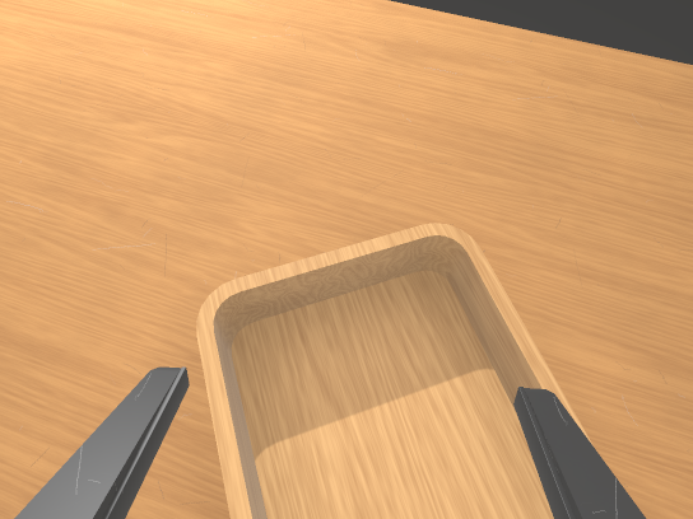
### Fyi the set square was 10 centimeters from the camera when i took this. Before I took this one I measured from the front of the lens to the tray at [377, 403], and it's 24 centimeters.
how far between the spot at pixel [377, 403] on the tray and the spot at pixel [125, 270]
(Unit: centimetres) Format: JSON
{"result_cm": 17.3}

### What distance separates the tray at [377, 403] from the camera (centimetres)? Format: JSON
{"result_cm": 24}

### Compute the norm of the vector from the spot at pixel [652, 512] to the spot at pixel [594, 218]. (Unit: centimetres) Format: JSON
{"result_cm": 17.3}

